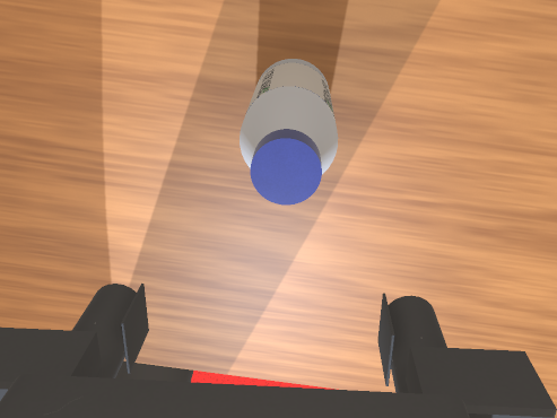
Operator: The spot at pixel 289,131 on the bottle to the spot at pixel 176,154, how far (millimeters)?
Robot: 161 mm
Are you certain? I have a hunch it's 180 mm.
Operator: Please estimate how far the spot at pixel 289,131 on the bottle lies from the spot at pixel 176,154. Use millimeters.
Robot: 161 mm
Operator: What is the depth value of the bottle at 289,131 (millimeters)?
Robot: 223 mm
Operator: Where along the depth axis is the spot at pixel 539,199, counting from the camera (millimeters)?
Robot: 368 mm
